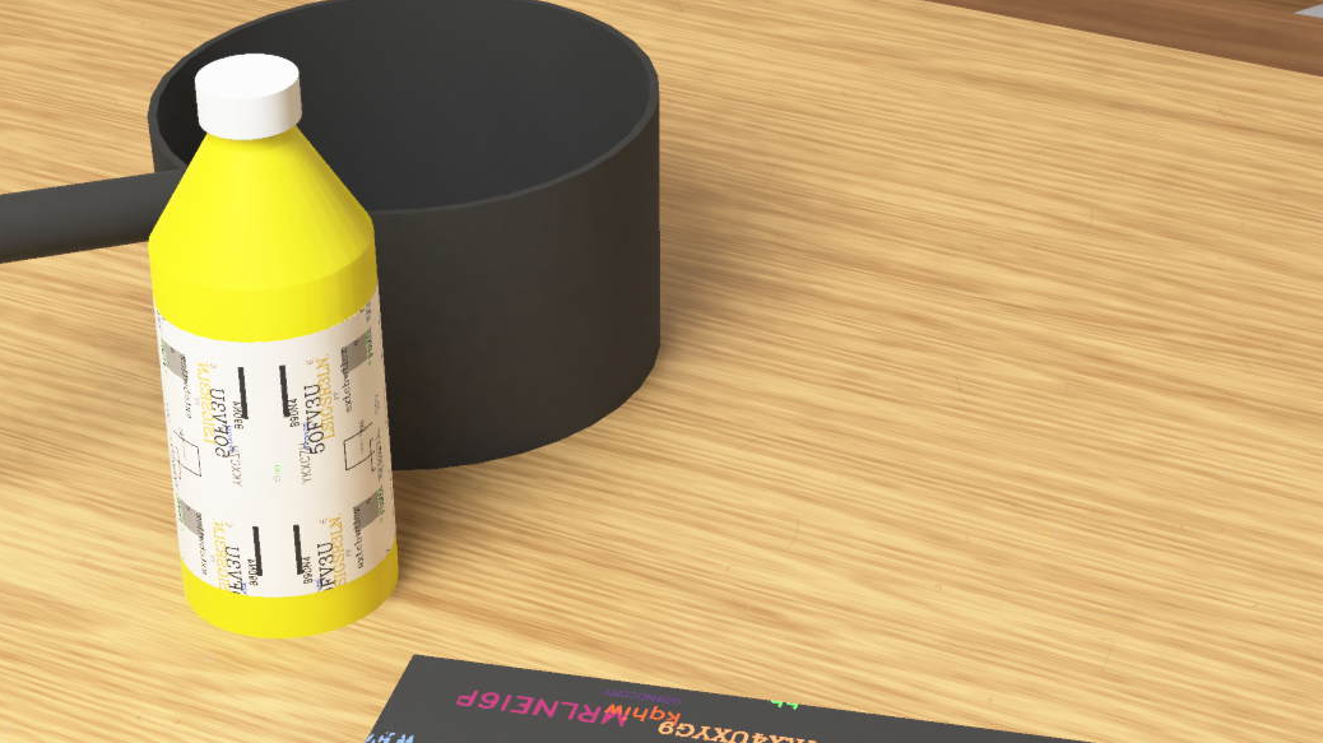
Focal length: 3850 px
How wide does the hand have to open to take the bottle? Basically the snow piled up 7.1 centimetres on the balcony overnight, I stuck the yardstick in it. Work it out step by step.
Distance from the camera ≈ 113.9 cm
Edge pixels: (160, 356), (382, 335)
Span in the image = √((382 − 160)² + (356 − 335)²) = 223 px
Actual span = distance from the camera × span in the image ÷ focal length = 113.9 × 223 ÷ 3850 = 6.6 cm
